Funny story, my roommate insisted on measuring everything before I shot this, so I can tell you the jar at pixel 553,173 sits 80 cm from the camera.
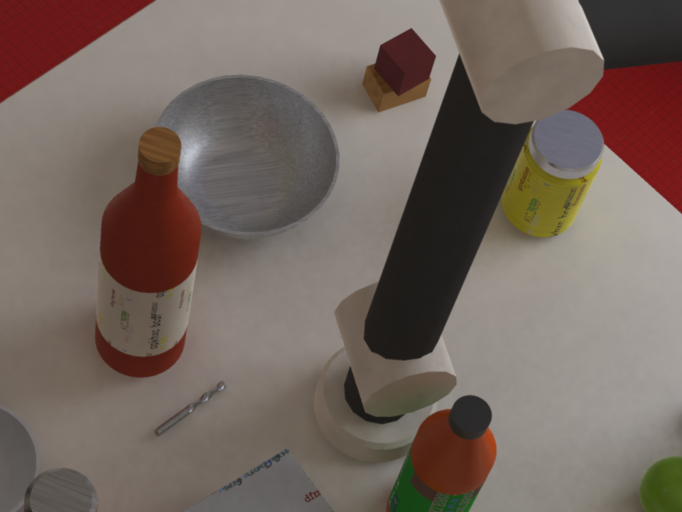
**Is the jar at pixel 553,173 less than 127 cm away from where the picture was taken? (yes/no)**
yes

